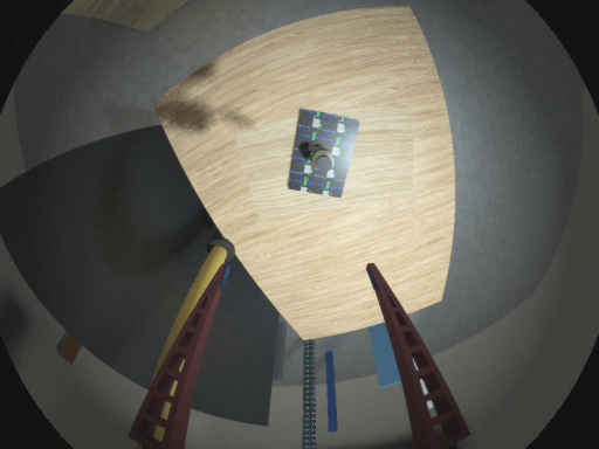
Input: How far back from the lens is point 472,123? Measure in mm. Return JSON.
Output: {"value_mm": 860}
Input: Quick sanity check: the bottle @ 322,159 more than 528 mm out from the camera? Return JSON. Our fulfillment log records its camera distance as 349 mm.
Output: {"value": false}
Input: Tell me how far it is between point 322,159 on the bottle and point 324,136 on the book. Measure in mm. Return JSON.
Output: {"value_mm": 96}
